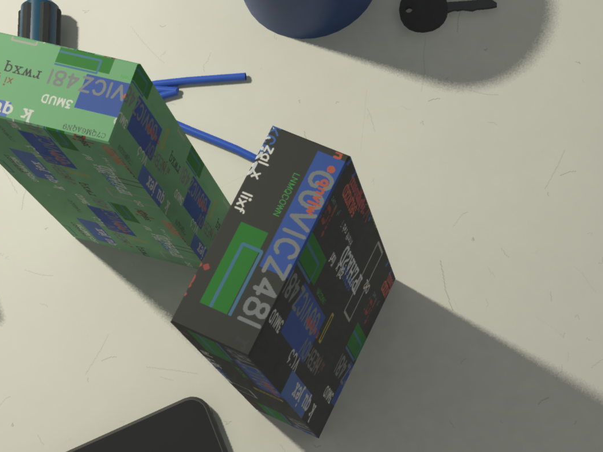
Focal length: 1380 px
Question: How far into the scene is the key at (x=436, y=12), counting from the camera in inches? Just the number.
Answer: 30

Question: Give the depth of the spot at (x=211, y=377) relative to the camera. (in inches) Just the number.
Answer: 28.2

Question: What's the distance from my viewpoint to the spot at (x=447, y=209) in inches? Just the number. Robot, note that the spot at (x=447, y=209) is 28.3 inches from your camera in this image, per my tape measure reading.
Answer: 28.3

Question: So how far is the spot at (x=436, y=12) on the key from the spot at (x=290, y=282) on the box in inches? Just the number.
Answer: 10.4

